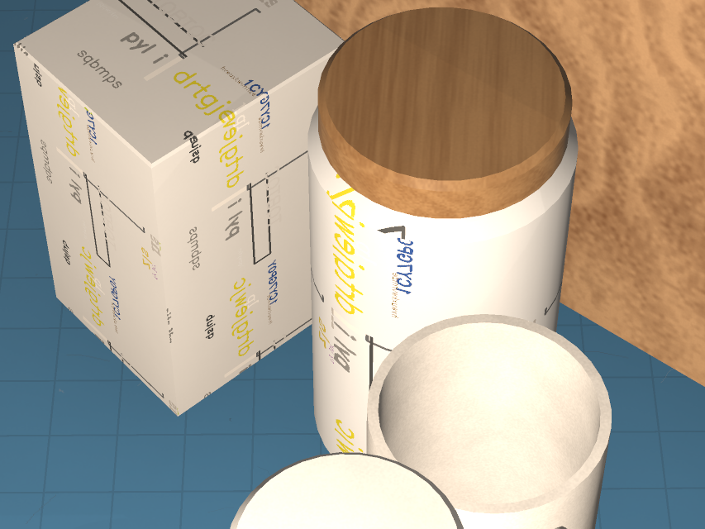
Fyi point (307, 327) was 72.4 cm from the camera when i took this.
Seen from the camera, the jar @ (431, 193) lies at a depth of 56.5 cm.
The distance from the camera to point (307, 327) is 72.4 cm.
